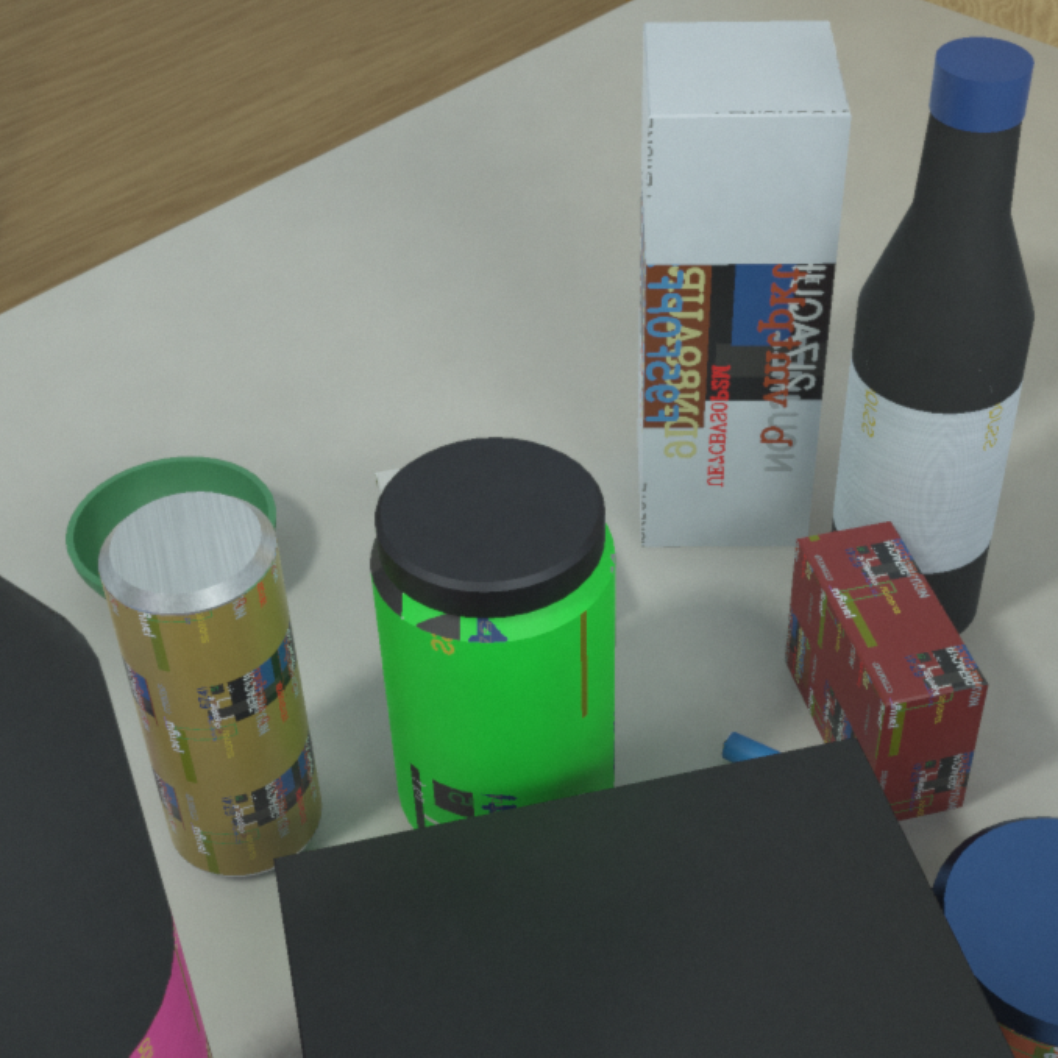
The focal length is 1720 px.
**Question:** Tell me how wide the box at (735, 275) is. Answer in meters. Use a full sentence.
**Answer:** For the box at (735, 275), the width is 0.069 m.

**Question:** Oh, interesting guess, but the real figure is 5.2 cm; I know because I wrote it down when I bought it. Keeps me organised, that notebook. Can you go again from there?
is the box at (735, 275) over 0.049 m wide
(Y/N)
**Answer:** Y

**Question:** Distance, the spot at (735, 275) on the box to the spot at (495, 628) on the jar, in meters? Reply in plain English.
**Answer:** Straight-line distance, the spot at (735, 275) on the box to the spot at (495, 628) on the jar: 0.136 m.

